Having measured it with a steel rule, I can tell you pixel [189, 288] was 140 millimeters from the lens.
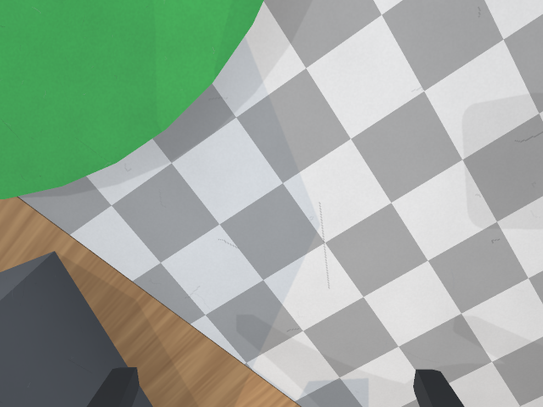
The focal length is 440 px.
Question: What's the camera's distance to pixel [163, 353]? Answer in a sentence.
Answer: The camera is 148 millimeters from pixel [163, 353].

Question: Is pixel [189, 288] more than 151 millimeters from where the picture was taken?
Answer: no

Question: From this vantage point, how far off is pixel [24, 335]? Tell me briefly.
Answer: 112 millimeters.

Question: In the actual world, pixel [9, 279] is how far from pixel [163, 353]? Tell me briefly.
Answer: Straight line: 53 millimeters.

